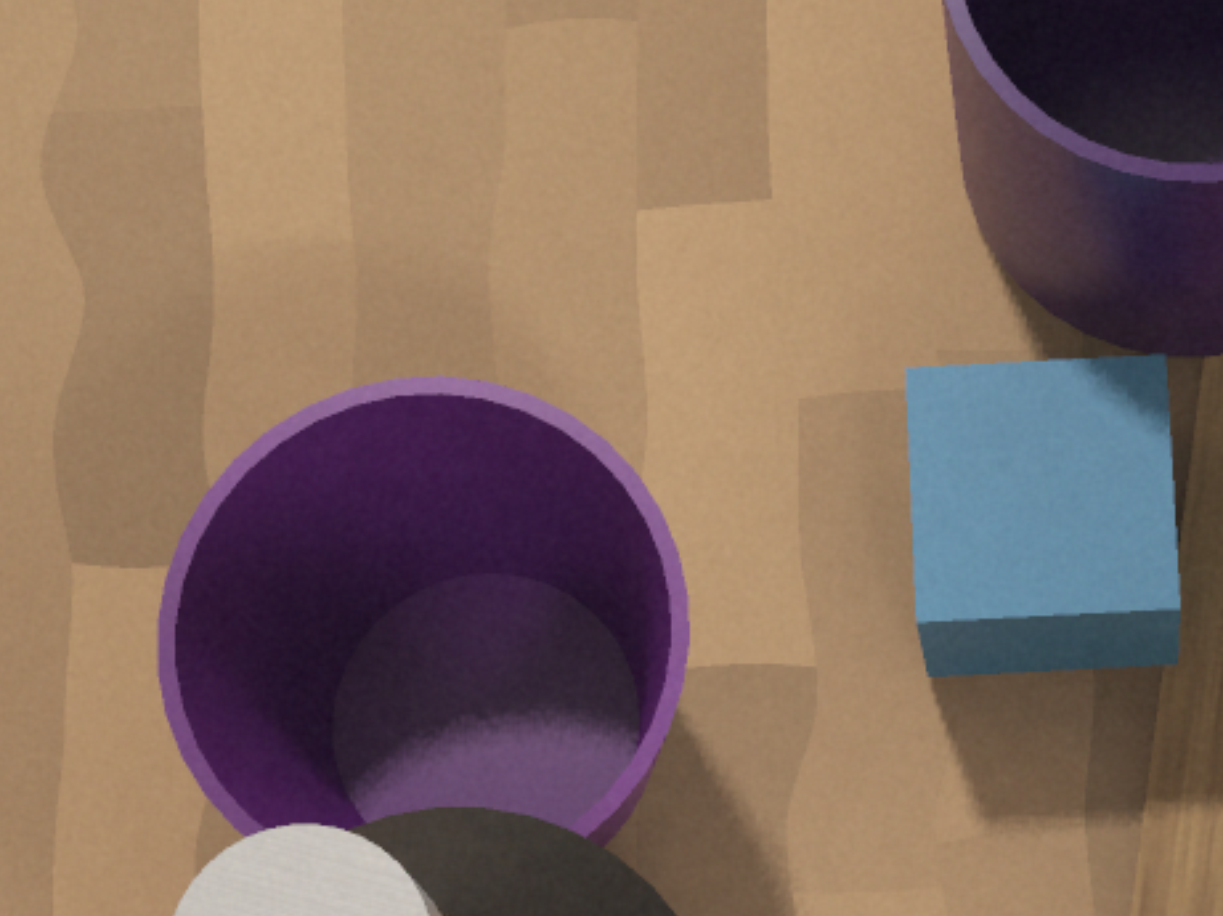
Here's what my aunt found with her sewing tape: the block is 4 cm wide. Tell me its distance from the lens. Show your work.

True size = 4.0 cm (from the question)
Endpoints: (914, 522), (1173, 509)
Apparent size = sqrt((1173 - 914)^2 + (522 - 509)^2) = 259 px
Focal length: about 4550 px
Distance from the camera = focal length * true size / apparent size = 4550 * 4.0 / 259 = 70.3 cm
